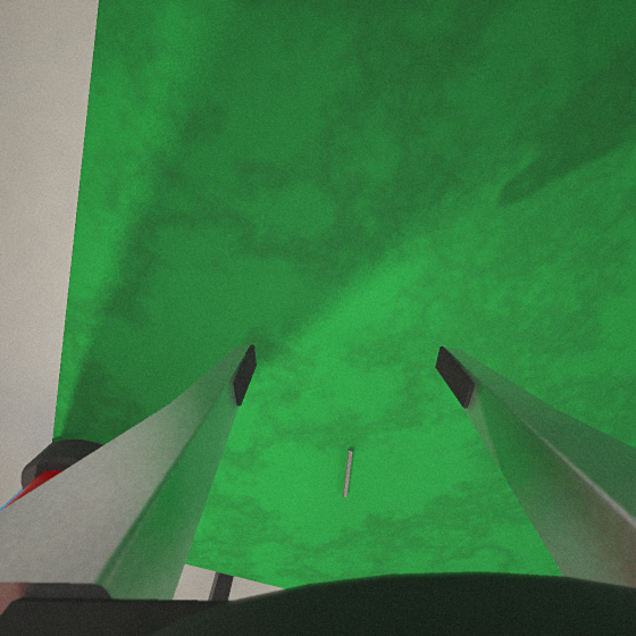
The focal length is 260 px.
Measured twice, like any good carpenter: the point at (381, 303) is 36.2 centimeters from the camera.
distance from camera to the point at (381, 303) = 36.2 centimeters
